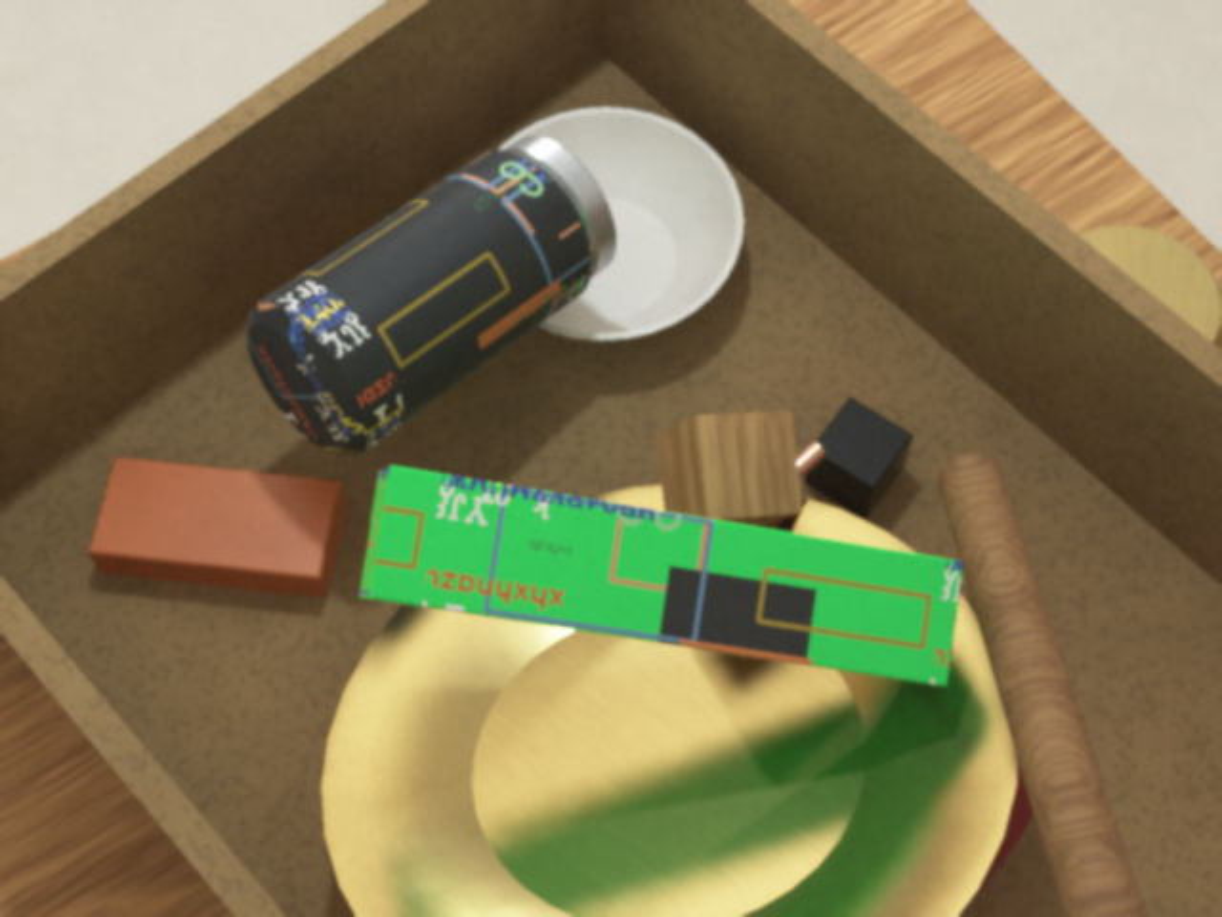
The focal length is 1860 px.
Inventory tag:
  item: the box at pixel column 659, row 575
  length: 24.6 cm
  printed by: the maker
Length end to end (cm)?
24.6 cm.
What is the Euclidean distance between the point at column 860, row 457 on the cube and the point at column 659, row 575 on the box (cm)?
20.7 cm.
